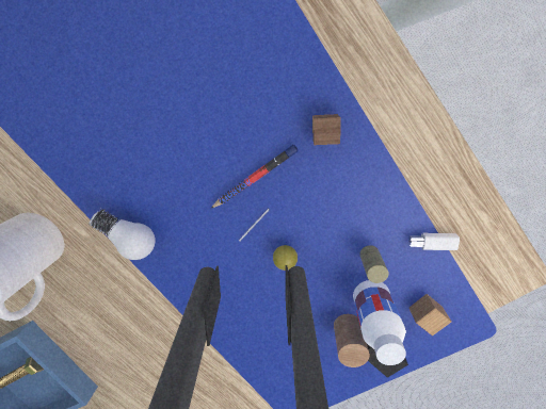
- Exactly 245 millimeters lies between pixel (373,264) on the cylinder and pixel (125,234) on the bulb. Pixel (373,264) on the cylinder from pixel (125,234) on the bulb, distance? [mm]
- 245 millimeters
